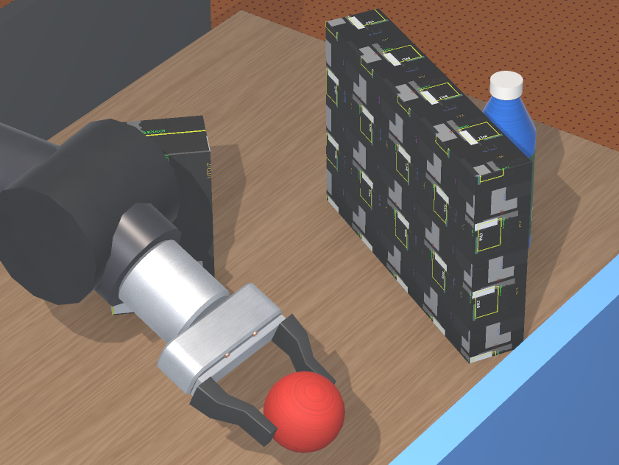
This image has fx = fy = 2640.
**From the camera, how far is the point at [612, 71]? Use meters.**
4.2 m.

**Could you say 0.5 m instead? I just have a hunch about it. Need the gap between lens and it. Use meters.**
4.2 m.

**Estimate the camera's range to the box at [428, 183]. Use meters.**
2.3 m.

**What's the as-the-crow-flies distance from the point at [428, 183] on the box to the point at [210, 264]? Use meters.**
0.2 m.

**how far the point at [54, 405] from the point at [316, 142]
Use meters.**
0.5 m.

